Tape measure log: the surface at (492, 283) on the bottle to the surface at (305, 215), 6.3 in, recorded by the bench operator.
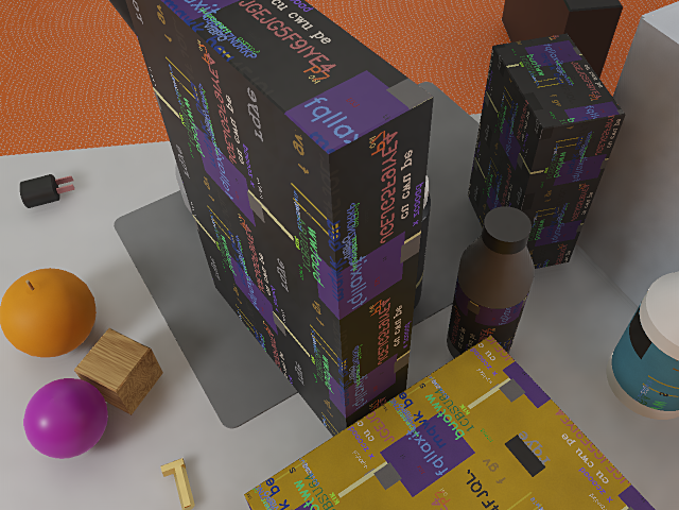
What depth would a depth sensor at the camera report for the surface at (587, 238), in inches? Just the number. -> 20
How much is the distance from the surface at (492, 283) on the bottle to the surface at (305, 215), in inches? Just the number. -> 6.3
